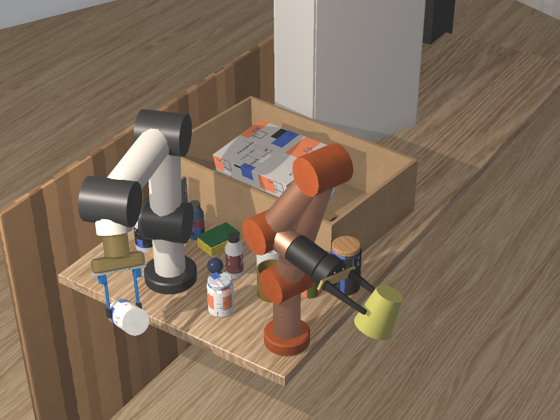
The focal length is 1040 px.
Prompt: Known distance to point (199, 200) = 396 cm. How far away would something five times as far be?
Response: 1980 cm

